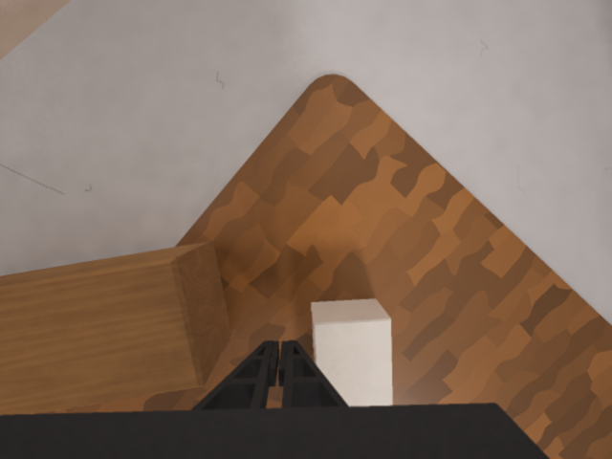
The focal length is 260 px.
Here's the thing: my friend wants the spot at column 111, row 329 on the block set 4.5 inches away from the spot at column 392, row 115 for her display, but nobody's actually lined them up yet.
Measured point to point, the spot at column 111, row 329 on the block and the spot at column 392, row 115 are 5.5 inches apart.
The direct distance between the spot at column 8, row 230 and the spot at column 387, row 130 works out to 7.2 inches.
